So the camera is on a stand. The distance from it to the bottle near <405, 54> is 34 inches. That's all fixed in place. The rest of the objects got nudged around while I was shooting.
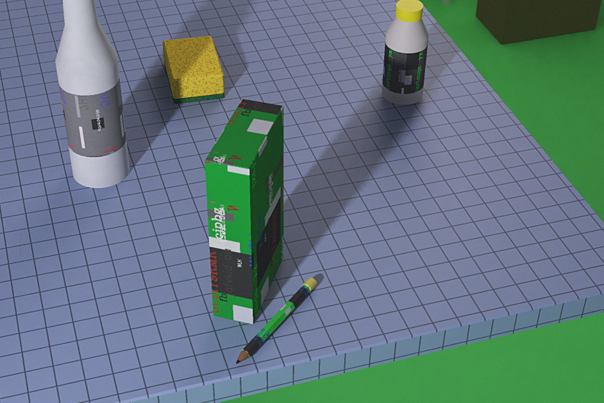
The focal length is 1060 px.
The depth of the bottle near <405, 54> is 34 inches.
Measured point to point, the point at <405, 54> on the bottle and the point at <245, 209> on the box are 11 inches apart.
